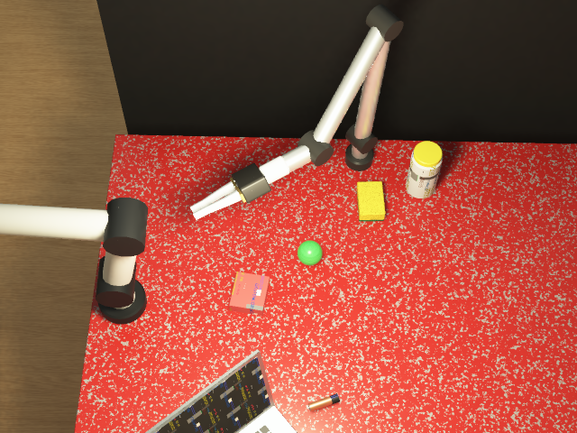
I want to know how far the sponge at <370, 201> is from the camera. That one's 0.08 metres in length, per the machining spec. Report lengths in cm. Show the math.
True span ≈ 8.0 cm (given)
Edge pixels: (369, 181), (372, 220)
Span in the image = √((372 - 369)² + (220 - 181)²) = 39 px
Focal length ≈ 960 px
Distance = focal length × true span / span in the image = 960 × 8.0 / 39 = 196.9 cm
